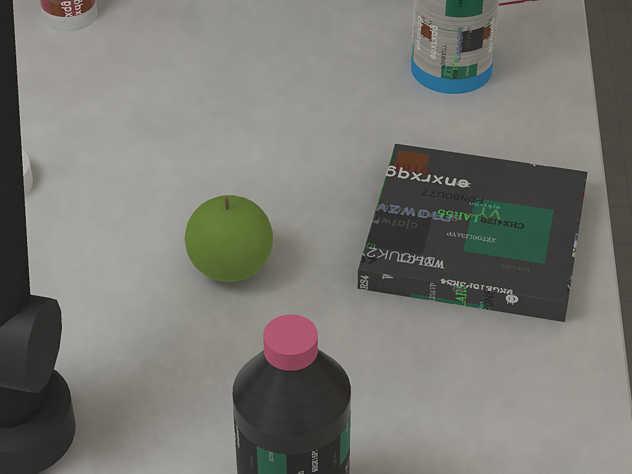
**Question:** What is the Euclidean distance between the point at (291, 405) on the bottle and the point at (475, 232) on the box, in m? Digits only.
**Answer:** 0.29

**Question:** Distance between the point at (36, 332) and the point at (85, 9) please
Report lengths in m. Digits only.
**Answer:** 0.47

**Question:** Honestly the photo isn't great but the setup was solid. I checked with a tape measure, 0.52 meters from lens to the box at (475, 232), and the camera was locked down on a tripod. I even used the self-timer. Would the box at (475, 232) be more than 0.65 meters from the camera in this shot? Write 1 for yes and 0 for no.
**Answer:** 0

